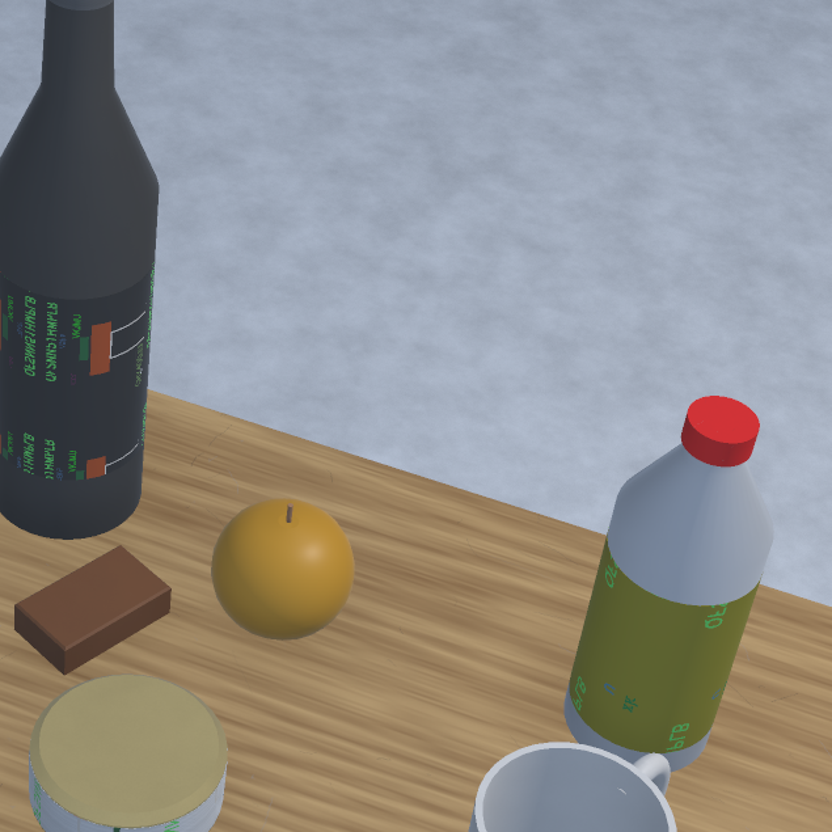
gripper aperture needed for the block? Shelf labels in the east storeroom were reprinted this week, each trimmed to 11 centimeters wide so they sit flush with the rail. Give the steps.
Distance ≈ 99.4 cm
Endpoints: (71, 572), (114, 645)
Size in pixels = √((114 - 71)² + (645 - 572)²) = 85 px
Focal length ≈ 2120 px
Real size = distance × size in pixels / focal length = 99.4 × 85 / 2120 = 4.0 cm
